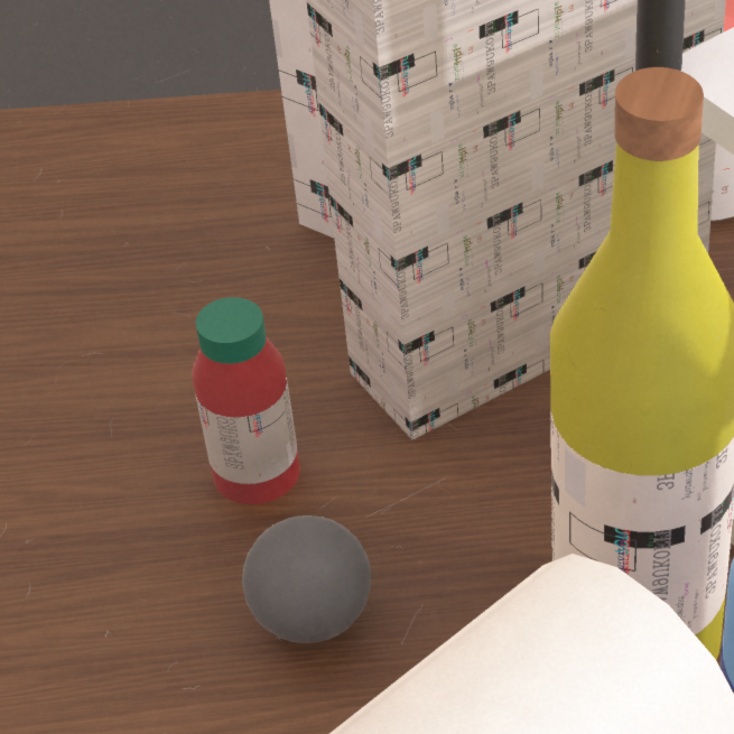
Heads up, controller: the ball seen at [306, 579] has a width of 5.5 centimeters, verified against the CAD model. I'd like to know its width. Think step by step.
Physical size ~ 5.5 cm (given)
So the width is 5.5 cm.
